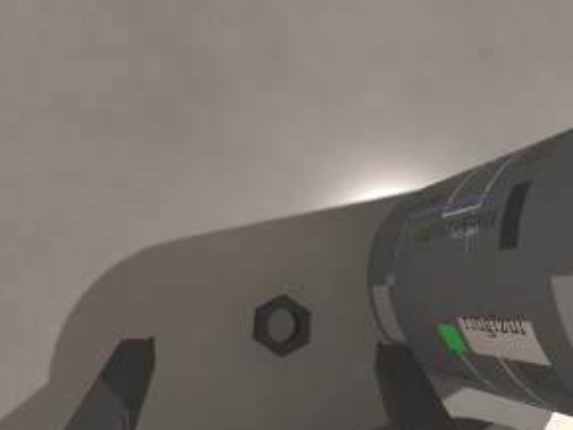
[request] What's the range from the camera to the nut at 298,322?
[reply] 139 mm
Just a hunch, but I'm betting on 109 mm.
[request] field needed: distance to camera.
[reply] 139 mm
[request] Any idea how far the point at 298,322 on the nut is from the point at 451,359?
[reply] 38 mm
